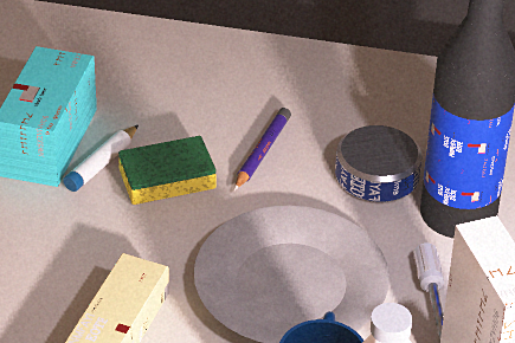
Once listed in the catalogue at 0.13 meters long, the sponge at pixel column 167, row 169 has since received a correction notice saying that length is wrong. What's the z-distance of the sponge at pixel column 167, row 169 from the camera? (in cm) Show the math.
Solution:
Real size ≈ 8.8 cm
Edge pixels: (123, 178), (210, 161)
Size in the image = sqrt((210 - 123)^2 + (178 - 161)^2) = 89 px
Focal length ≈ 1600 px
Distance = focal length * real size / size in the image = 1600 * 8.8 / 89 = 158.2 cm
